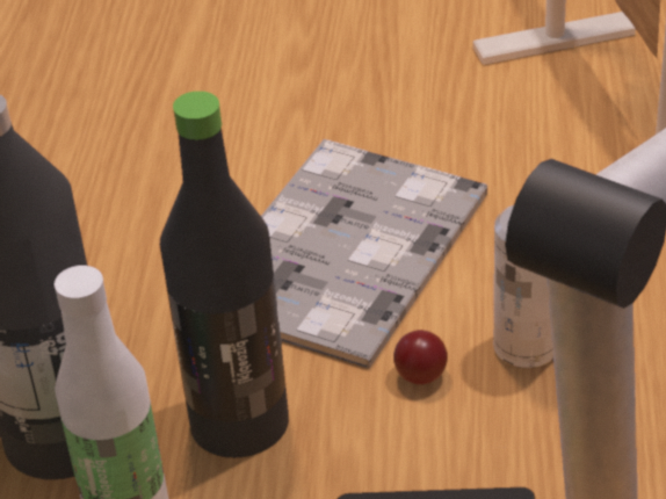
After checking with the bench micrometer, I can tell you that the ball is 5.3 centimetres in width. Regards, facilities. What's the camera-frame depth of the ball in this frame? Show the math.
Real size ≈ 5.3 cm, as given
Edge pixels: (393, 356), (447, 356)
Size in pixels = 447 − 393 = 54 px
Focal length ≈ 1700 px
Depth = focal length × real size / size in pixels = 1700 × 5.3 / 54 = 166.9 cm
